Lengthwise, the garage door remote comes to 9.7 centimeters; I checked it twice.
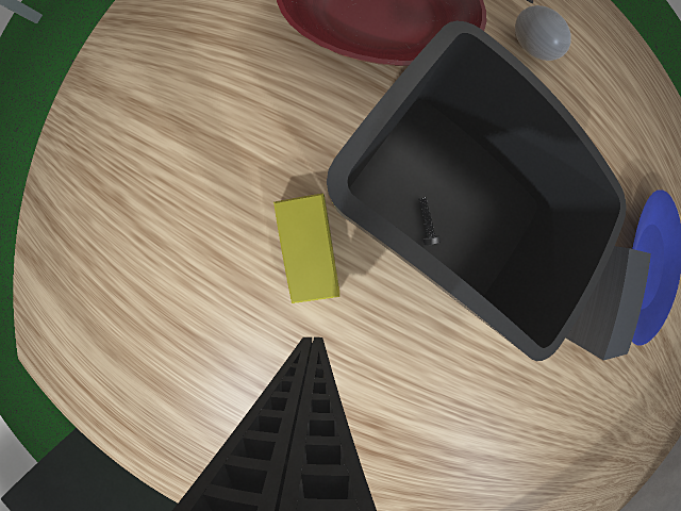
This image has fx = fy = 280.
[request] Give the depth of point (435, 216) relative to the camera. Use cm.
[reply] Point (435, 216) sits about 14.7 centimeters away.
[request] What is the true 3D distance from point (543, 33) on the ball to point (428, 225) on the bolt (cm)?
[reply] I get 15.6 centimeters.
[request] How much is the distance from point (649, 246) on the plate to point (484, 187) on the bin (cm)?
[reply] I'd say 22.1 centimeters.
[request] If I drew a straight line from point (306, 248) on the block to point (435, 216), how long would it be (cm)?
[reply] Around 7.3 centimeters, point to point.
